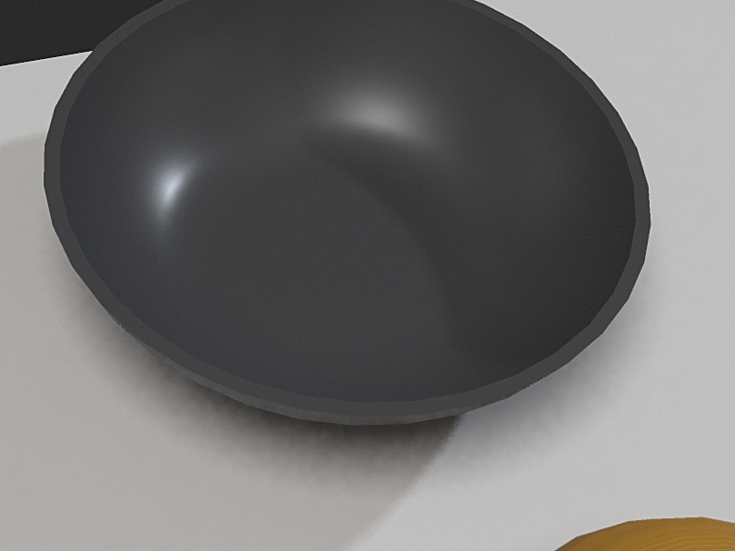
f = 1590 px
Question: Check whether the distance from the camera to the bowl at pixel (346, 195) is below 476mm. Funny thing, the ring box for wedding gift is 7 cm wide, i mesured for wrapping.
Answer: yes

